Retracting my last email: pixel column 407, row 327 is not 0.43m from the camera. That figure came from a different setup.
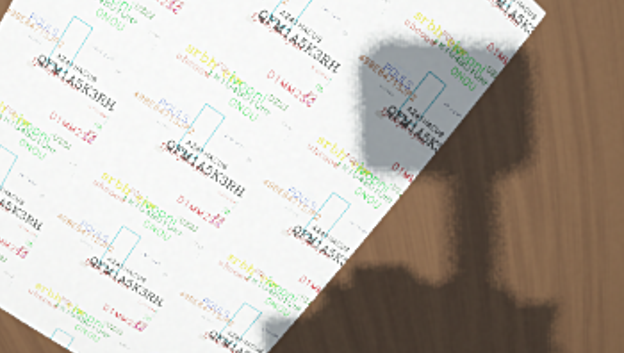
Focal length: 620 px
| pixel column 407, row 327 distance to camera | 0.33m |
